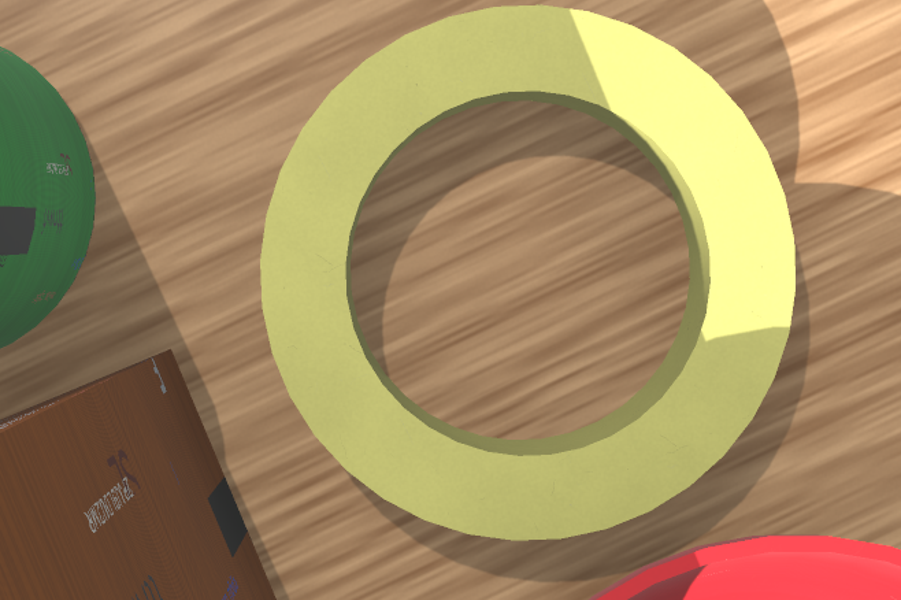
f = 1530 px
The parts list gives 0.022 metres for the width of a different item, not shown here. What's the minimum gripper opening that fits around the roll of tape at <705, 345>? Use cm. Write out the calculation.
Depth ~ 31.8 cm
Edge pixels: (260, 273), (794, 273)
Span in pixels = 794 - 260 = 534 px
Real span = depth * span in pixels / focal length = 31.8 * 534 / 1530 = 11.1 cm
